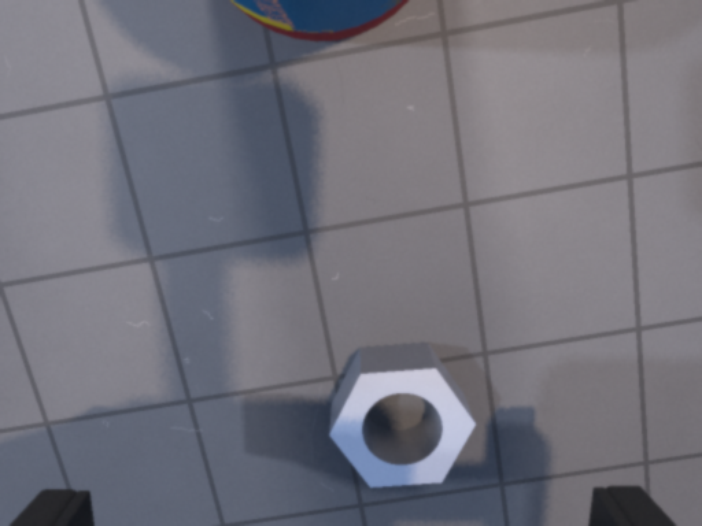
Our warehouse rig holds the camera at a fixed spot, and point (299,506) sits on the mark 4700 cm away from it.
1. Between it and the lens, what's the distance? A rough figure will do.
Roughly 17 cm. The 4700 cm figure must have the wrong number or unit.
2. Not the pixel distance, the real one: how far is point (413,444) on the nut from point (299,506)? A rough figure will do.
About 4 cm.
